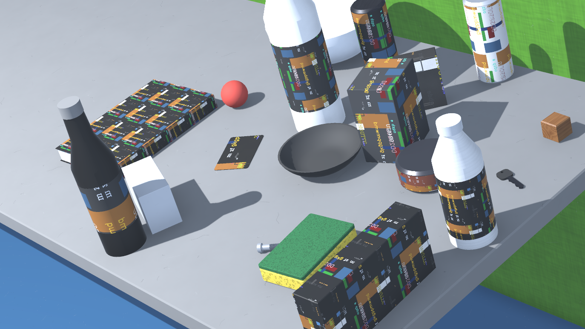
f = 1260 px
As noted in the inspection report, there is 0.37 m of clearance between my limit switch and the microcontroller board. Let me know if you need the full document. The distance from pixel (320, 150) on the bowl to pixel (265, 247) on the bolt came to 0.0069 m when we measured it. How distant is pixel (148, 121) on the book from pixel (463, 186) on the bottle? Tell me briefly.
About 0.65 m, straight-line.

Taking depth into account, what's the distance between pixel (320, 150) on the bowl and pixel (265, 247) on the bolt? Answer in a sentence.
I think there's been a mix-up: it looks like 0.23 m, not 0.0069 m.

